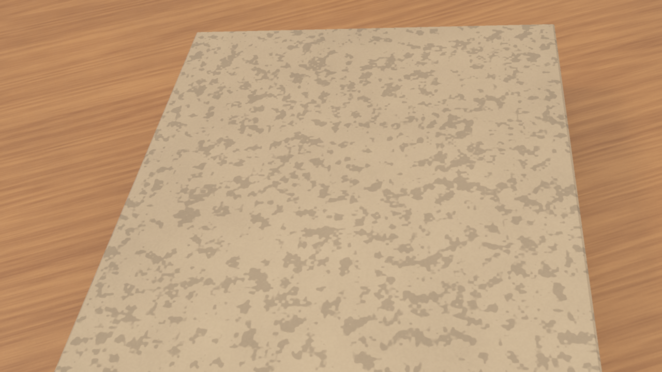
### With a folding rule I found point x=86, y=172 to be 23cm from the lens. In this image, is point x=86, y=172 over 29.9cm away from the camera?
no

